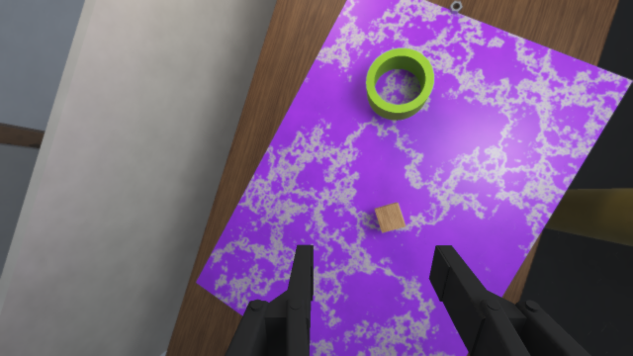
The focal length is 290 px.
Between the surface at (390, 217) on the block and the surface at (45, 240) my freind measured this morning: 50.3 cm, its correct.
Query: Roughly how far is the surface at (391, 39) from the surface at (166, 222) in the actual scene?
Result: ~60.7 cm
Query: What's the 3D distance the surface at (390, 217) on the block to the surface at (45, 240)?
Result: 50.3 cm
